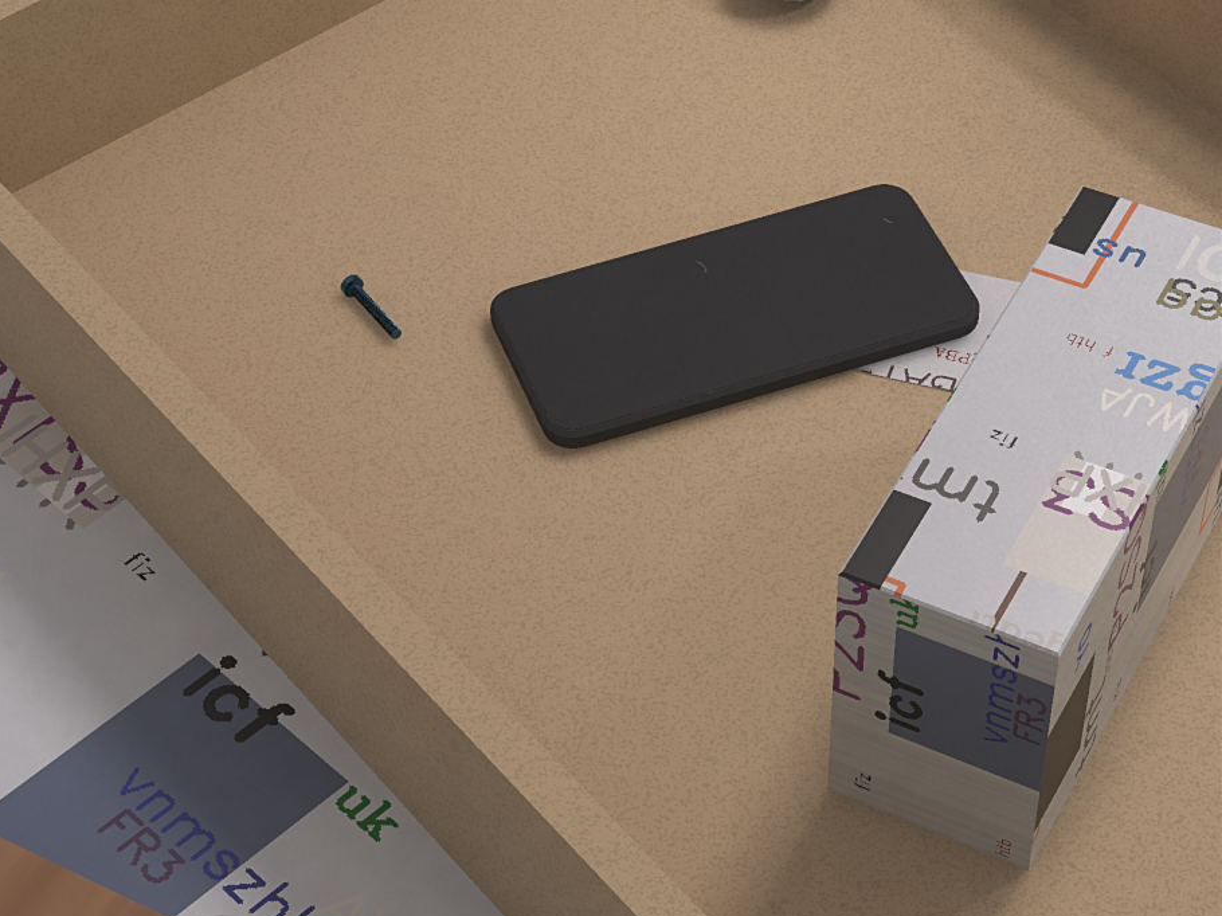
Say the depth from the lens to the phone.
About 37.9 in.
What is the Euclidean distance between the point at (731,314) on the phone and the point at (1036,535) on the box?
About 8.2 in.
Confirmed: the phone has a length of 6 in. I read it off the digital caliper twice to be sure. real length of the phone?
6 in.
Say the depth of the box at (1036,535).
About 31.1 in.
